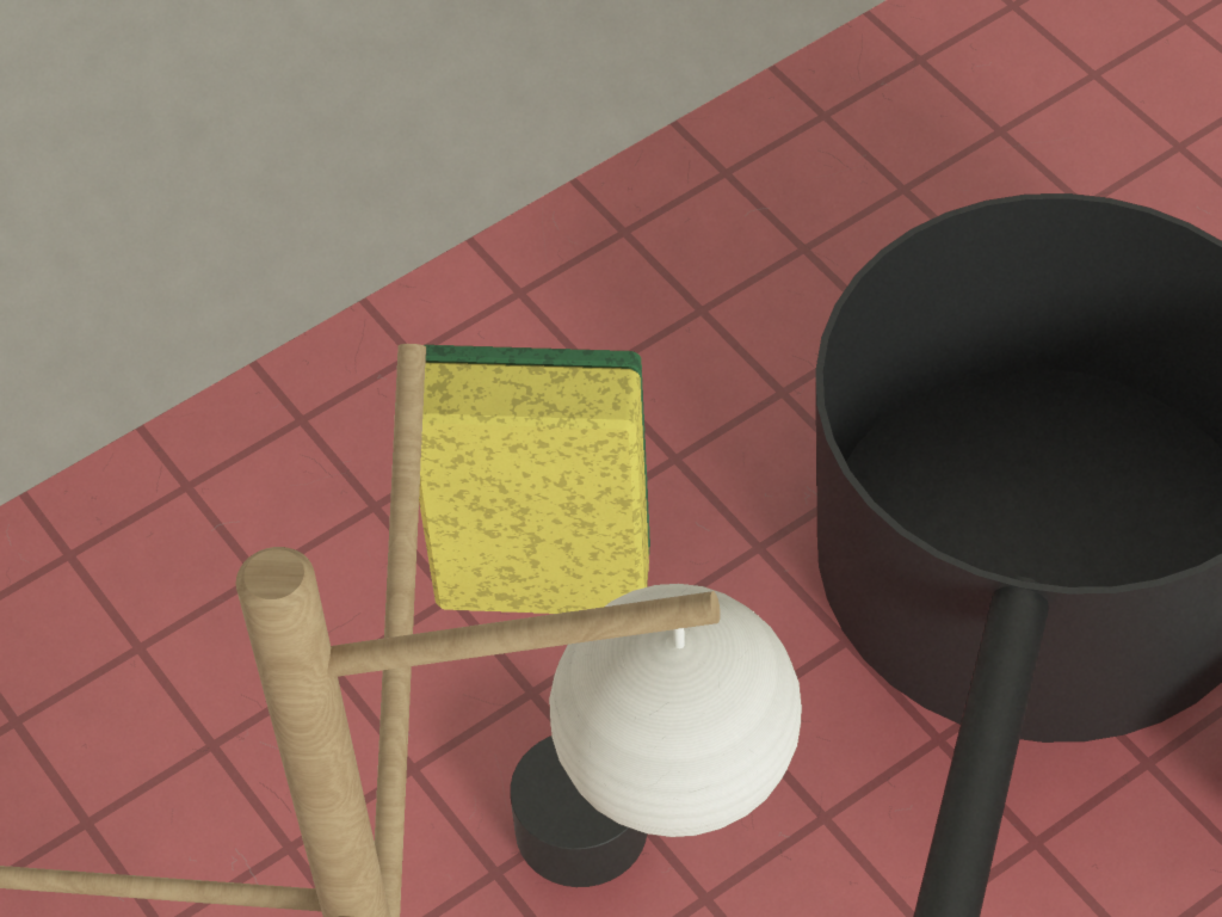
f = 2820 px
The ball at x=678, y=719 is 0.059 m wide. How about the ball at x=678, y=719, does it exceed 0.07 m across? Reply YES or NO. NO
